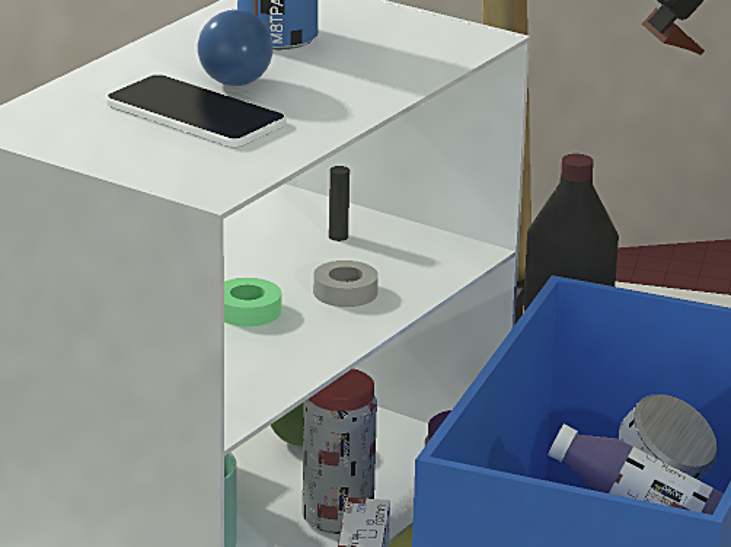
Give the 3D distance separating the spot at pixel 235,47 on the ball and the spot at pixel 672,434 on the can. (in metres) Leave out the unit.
0.51
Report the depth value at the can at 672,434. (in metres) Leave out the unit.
2.41
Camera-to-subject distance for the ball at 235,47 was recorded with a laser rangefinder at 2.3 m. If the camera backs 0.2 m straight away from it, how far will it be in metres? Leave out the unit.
2.5
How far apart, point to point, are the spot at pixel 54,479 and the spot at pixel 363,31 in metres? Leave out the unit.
0.49
